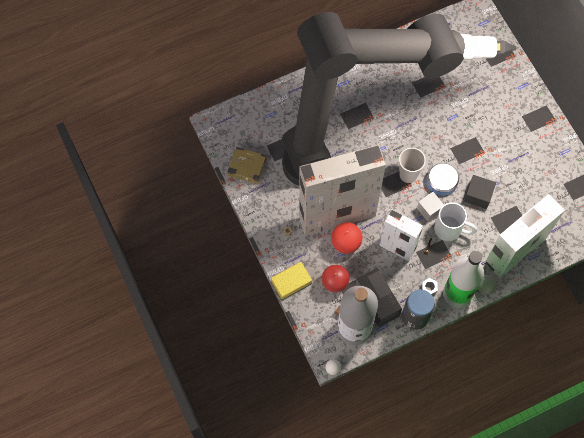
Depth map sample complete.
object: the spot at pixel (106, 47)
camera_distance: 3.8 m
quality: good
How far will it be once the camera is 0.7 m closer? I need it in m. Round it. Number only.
3.1

